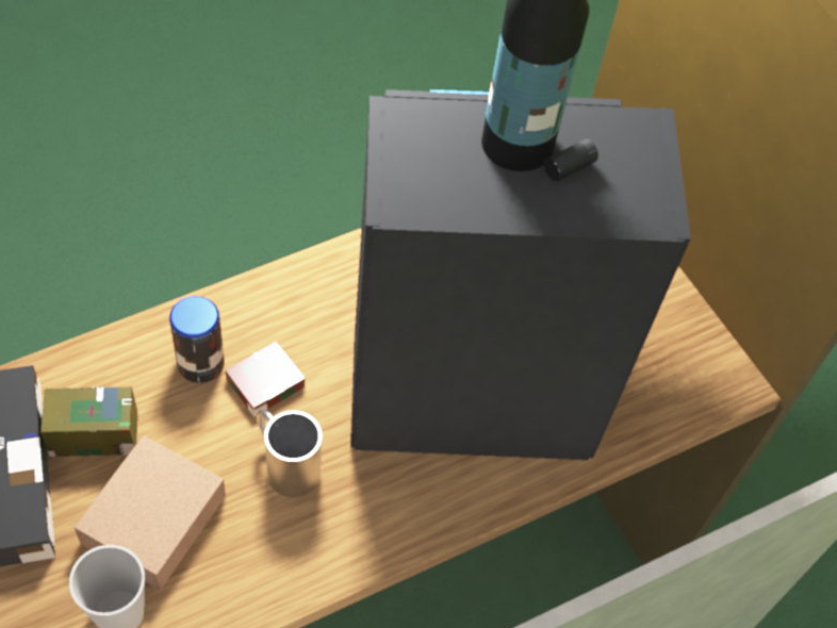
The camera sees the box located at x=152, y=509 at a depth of 154 centimeters.
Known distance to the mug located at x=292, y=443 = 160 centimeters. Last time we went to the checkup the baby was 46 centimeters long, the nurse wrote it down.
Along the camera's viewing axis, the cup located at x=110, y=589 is 151 centimeters out.
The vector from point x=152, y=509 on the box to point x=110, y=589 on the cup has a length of 11 centimeters.
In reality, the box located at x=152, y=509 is 13 centimeters wide.
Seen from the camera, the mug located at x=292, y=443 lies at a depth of 160 centimeters.
